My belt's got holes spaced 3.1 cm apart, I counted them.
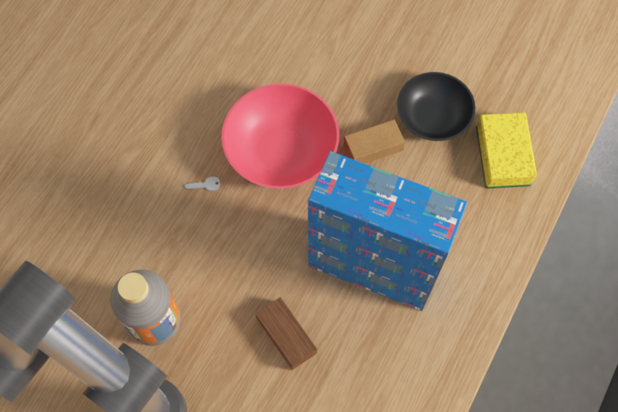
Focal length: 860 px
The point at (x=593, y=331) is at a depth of 173.7 cm.
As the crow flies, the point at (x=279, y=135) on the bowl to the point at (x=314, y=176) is 9.6 cm.
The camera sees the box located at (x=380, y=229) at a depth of 85.2 cm.
